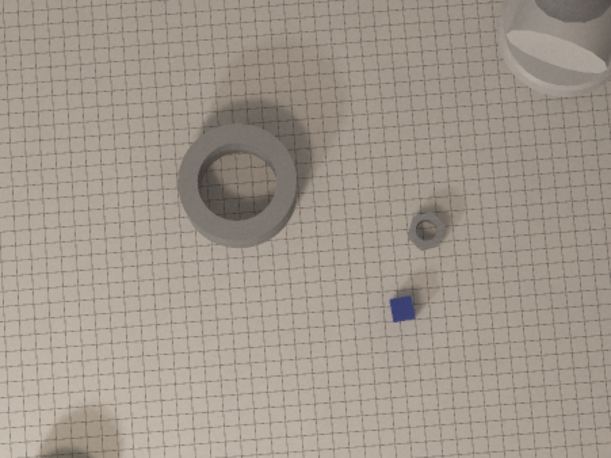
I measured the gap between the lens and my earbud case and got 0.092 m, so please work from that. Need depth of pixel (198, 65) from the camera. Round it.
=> It's roughly 2.2 m from the lens.
